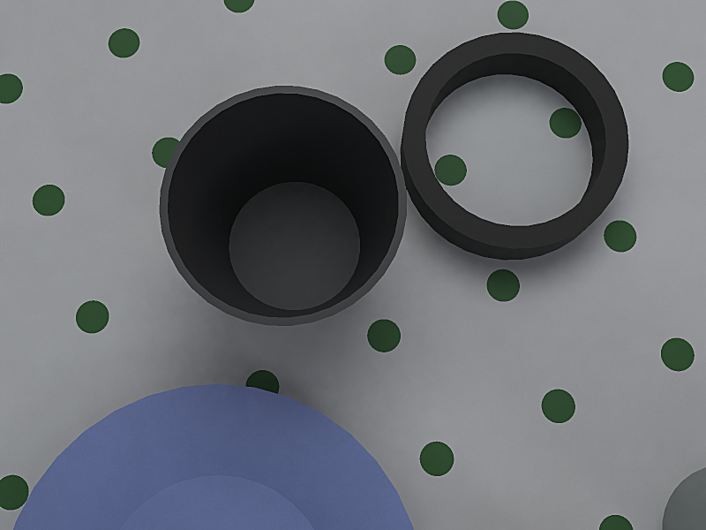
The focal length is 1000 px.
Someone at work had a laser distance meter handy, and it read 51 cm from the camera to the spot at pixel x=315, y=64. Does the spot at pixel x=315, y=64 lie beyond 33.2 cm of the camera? Yes.
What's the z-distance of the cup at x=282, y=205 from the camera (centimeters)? 49.1 cm.
